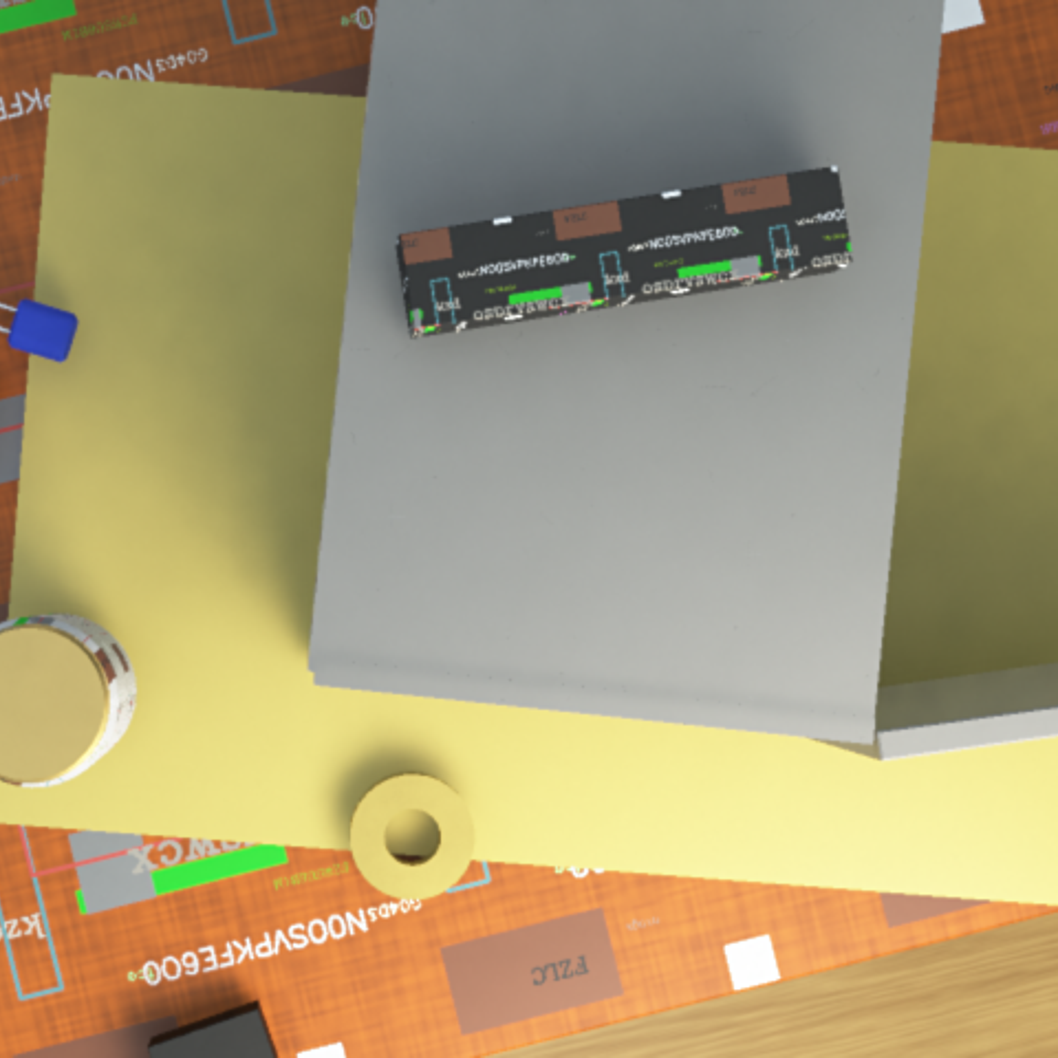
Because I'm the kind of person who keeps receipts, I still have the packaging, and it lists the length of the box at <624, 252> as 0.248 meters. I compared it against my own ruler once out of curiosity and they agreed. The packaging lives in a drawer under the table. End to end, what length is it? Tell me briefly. 0.248 meters end to end.
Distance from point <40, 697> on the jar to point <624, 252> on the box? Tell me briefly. Straight line: 0.458 meters.
